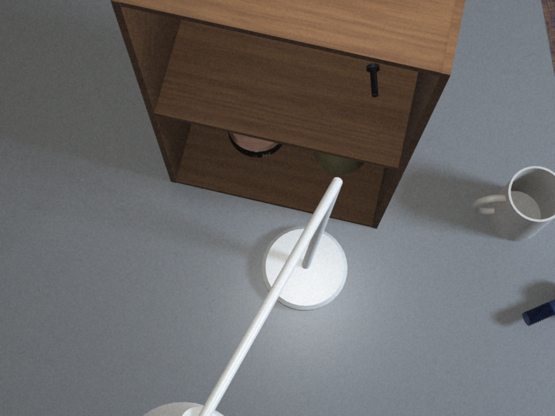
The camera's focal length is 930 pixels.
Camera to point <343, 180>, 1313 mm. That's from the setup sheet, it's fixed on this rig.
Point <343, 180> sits 1313 mm from the camera.
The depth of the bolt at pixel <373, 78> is 1059 mm.
